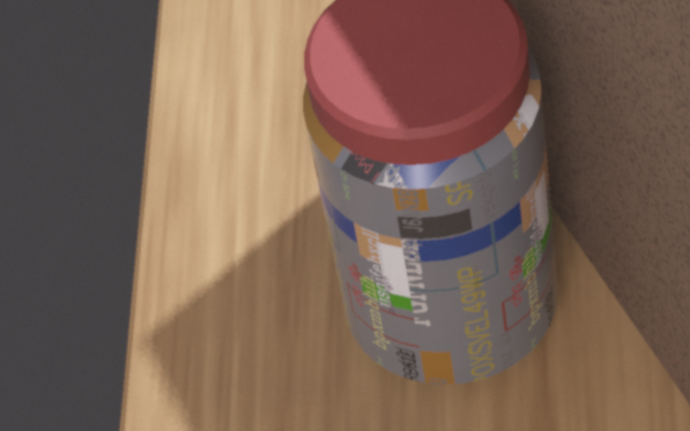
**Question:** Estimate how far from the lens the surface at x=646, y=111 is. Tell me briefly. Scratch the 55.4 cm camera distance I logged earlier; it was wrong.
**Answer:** The z-distance from the camera to the surface at x=646, y=111 is 62.5 cm.

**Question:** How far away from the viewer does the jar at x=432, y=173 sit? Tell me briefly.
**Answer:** Relative to the camera, the jar at x=432, y=173 sits at a depth of 63.4 cm.

